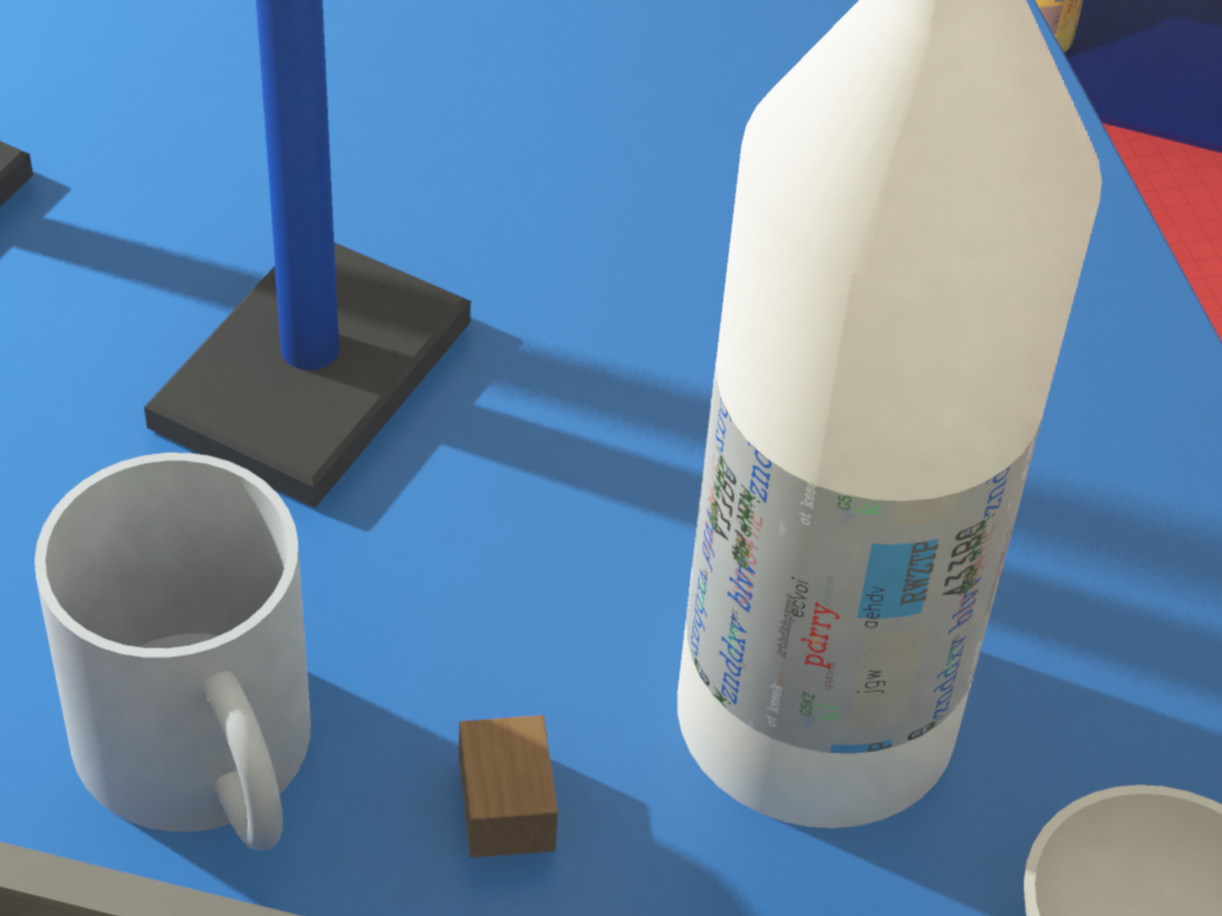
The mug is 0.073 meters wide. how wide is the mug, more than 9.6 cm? No.
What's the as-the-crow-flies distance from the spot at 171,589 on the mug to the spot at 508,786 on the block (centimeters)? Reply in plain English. 12.6 cm
